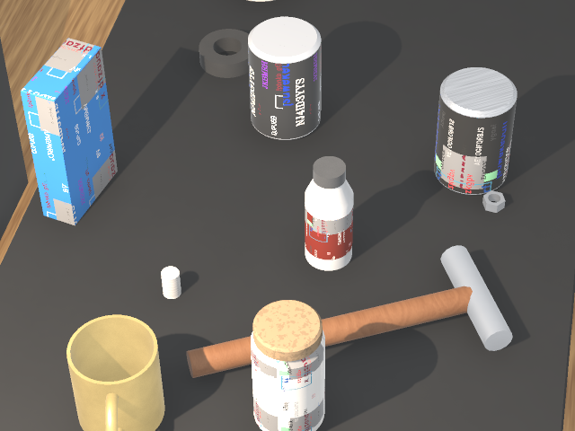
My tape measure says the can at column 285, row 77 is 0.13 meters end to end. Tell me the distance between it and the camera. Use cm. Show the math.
Physical size = 13.0 cm (given)
Endpoints: (284, 17), (284, 139)
Apparent size = 139 − 17 = 122 px
Focal length ≈ 1440 px
Depth = focal length × physical size ÷ apparent size = 1440 × 13.0 ÷ 122 = 153.4 cm
